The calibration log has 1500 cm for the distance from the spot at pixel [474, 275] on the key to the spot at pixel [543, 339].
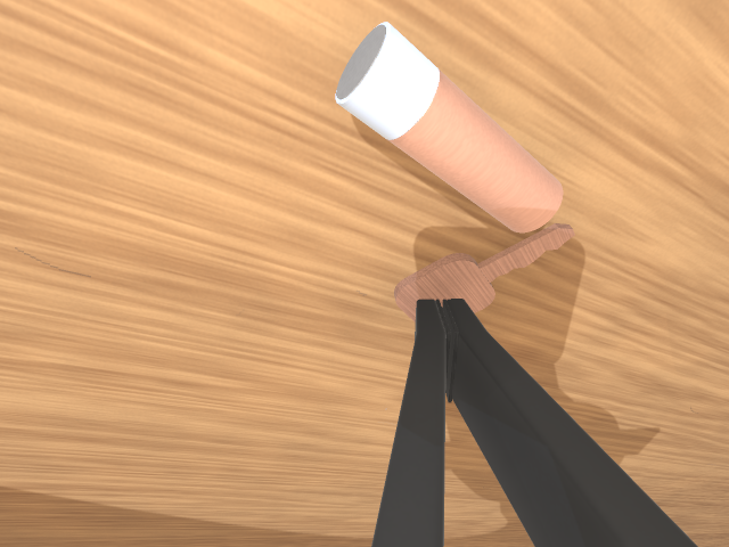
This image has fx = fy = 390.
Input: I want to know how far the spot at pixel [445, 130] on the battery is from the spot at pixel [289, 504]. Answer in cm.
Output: around 25.6 cm
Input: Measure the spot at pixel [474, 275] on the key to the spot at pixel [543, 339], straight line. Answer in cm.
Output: It looks closer to 5.4 cm, so I'd double-check that 1500 cm.
